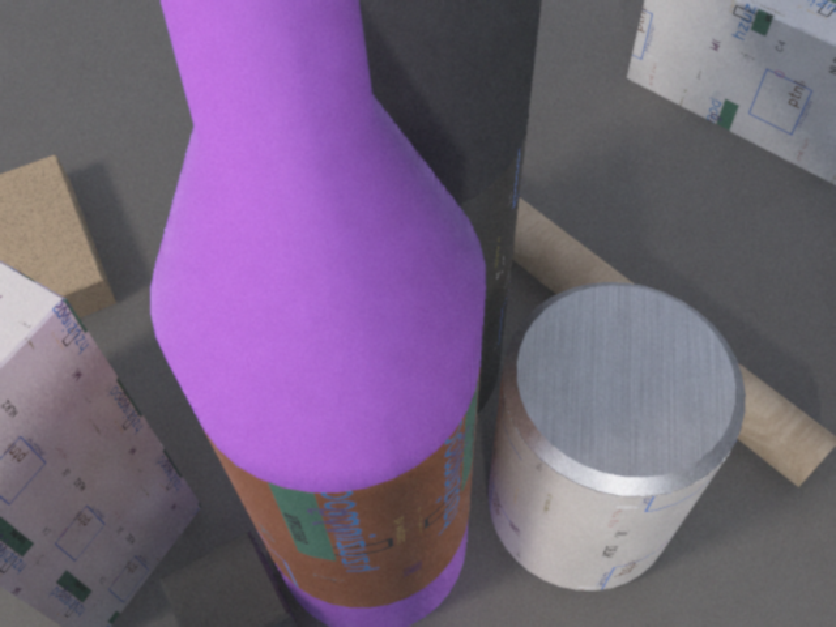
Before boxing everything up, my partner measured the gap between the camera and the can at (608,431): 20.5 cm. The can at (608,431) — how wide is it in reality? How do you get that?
Depth = 20.5 cm, as given
Edges: (503, 368), (698, 498)
Apparent size = √((698 − 503)² + (498 − 368)²) = 234 px
Focal length ≈ 900 px
Physical size = depth × apparent size / focal length = 20.5 × 234 / 900 = 5.3 cm
